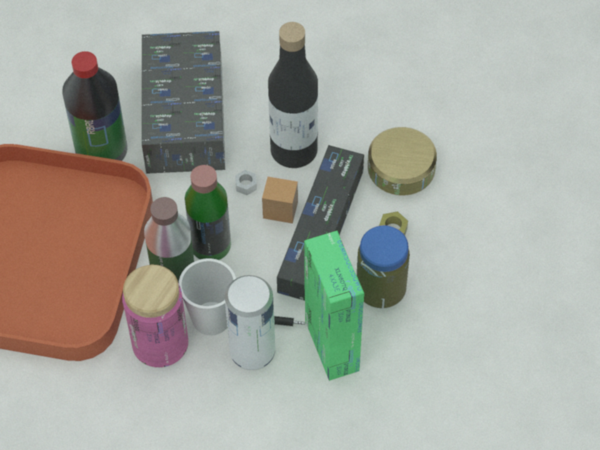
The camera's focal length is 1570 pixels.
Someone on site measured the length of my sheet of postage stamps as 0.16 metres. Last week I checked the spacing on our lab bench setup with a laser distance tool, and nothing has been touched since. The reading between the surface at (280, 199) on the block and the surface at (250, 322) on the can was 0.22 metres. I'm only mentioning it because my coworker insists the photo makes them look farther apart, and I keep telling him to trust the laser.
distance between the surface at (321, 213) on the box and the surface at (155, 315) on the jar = 0.27 metres
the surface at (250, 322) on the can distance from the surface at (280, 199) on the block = 0.22 metres
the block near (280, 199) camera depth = 1.87 metres
